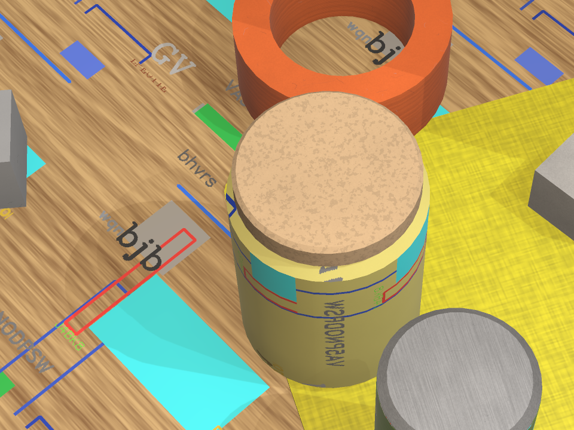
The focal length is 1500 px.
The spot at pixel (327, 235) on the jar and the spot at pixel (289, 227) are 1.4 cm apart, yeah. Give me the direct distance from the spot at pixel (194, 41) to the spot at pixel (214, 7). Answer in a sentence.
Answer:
Between the spot at pixel (194, 41) and the spot at pixel (214, 7), the distance is 2.2 cm.
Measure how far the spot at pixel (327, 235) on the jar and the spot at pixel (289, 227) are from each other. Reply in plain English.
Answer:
Straight-line distance, the spot at pixel (327, 235) on the jar to the spot at pixel (289, 227): 1.4 cm.
